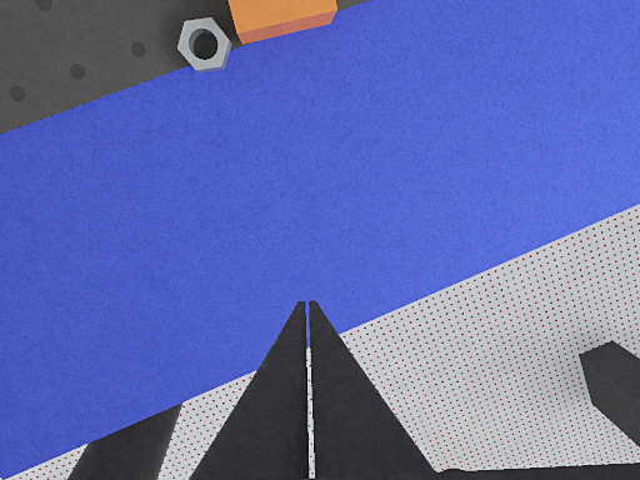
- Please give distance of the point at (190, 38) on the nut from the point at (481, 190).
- 21 centimetres
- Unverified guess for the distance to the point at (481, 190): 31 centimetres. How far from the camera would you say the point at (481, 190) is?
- 28.9 centimetres
